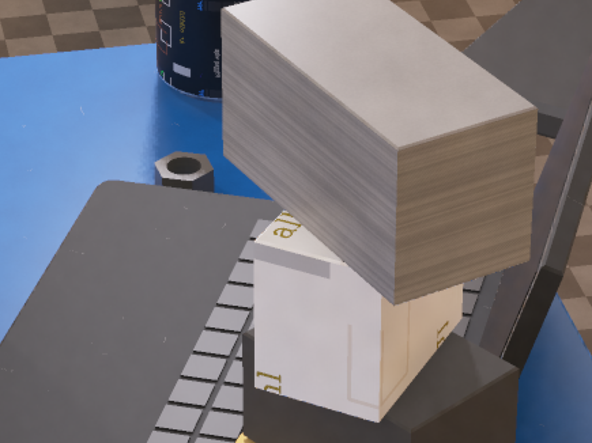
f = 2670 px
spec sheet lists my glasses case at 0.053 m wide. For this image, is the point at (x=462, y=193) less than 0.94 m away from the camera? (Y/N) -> Y.
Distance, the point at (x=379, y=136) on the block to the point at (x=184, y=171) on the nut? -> 0.549 m.
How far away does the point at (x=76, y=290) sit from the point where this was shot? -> 1.193 m.
